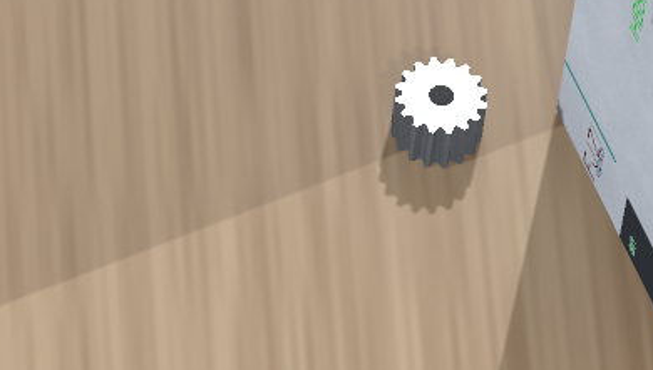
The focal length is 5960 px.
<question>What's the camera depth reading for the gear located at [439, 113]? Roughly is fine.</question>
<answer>141cm</answer>
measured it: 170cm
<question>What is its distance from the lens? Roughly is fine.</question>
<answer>170cm</answer>
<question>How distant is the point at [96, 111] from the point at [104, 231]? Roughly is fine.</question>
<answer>4cm</answer>
